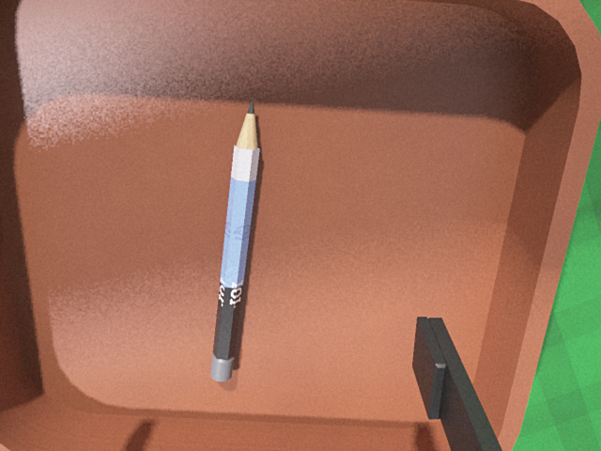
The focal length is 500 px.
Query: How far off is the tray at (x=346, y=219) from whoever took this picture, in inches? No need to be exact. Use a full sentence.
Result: Seen from the camera, the tray at (x=346, y=219) lies at a depth of 7 inches.
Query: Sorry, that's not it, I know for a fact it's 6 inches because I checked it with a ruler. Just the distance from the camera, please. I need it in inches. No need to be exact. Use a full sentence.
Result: The distance from the camera to the tray at (x=346, y=219) is 6 inches.
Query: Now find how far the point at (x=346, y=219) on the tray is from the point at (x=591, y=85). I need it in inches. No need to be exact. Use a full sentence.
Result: The point at (x=346, y=219) on the tray and the point at (x=591, y=85) are 3 inches apart.
